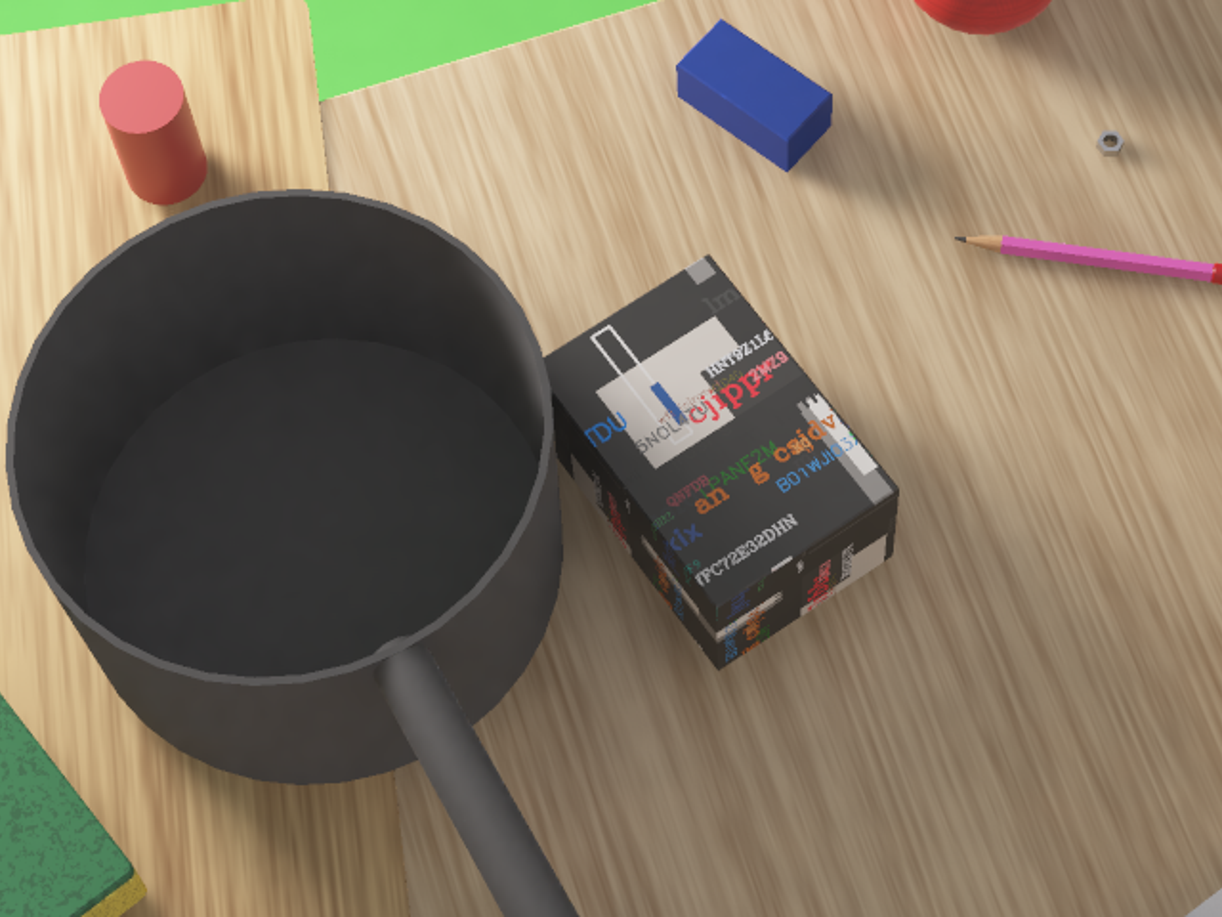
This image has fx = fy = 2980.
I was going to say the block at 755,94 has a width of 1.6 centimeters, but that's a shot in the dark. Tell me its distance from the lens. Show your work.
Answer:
Actual size ~ 3.6 cm
Endpoints: (729, 130), (778, 60)
Size in the image = sqrt((778 - 729)**2 + (130 - 60)**2) = 85 px
Depth = focal length * actual size / size in the image = 2980 * 3.6 / 85 = 126.2 cm
